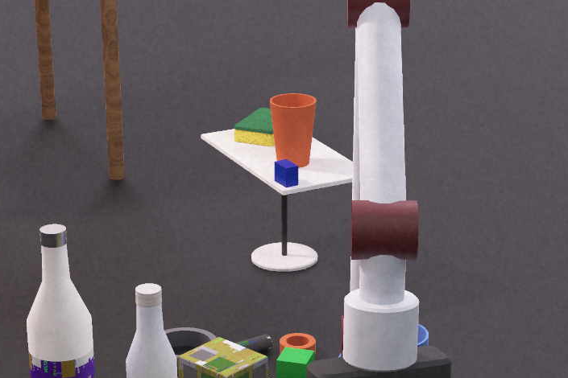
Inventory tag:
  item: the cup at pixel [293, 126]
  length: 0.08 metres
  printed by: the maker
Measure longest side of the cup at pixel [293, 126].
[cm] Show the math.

Real size ≈ 8.0 cm (from the question)
No estimate is needed, so the answer is 8.0 cm.
